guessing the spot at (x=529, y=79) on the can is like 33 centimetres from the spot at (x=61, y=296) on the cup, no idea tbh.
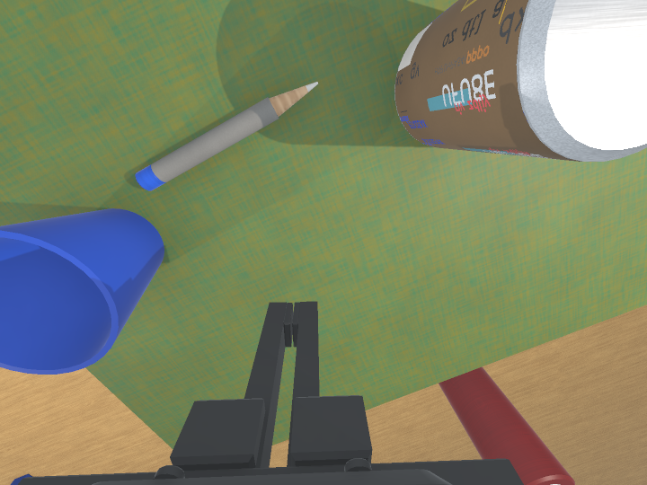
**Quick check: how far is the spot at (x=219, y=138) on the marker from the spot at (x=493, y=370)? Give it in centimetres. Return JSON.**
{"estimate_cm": 173.7}

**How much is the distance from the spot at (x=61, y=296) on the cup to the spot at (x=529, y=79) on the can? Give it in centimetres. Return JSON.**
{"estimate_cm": 25}

